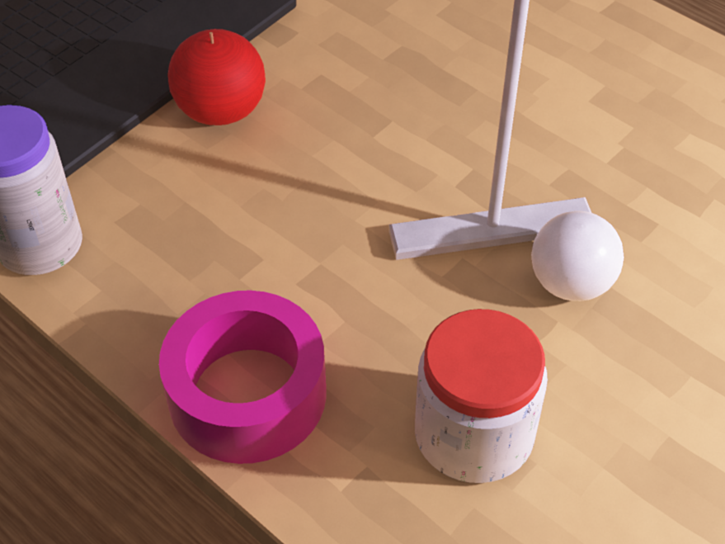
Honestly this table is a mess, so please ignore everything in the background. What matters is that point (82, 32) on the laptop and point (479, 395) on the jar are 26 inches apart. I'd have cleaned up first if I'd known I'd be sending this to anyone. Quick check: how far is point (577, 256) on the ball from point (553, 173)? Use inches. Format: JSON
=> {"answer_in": 7}
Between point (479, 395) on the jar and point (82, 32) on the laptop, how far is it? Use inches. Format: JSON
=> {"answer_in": 26}
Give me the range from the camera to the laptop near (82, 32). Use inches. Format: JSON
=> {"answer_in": 48}
